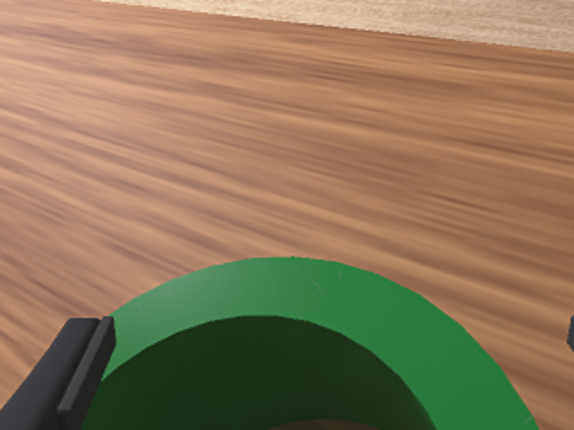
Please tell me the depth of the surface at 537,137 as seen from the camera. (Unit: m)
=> The surface at 537,137 sits about 0.186 meters away.
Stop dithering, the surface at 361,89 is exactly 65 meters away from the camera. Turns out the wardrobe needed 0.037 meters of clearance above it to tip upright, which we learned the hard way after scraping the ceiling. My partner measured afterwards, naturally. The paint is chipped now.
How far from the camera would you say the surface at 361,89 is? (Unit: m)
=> 65 meters can't be right. It looks like about 0.225 meters.
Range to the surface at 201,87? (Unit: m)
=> 0.258 meters.
